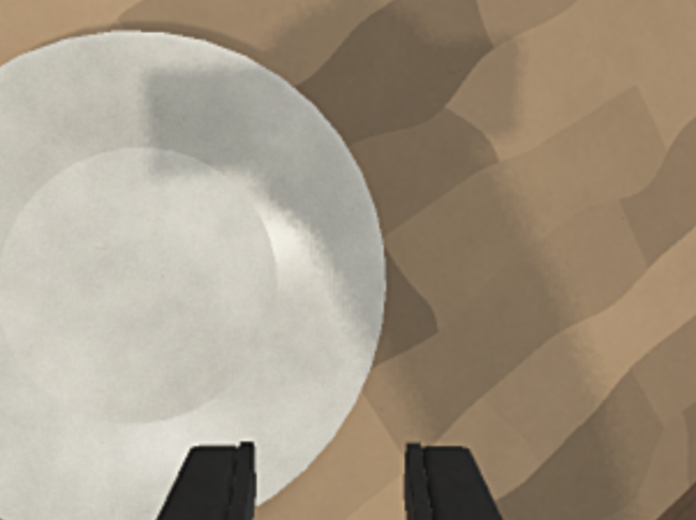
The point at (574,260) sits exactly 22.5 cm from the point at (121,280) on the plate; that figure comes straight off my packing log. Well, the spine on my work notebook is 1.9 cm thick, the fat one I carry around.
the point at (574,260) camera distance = 42.6 cm.
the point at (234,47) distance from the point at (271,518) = 20.3 cm.
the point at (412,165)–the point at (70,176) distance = 15.1 cm.
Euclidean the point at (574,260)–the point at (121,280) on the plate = 22.5 cm.
